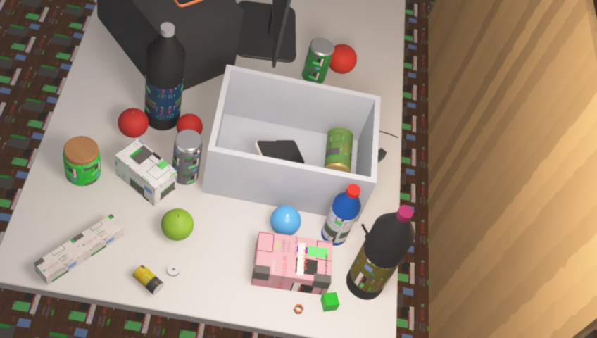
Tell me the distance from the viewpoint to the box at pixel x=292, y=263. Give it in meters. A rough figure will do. 1.6
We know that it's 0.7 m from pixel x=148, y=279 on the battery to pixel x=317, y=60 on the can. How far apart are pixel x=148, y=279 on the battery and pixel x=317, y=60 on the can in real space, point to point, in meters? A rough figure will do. 0.7
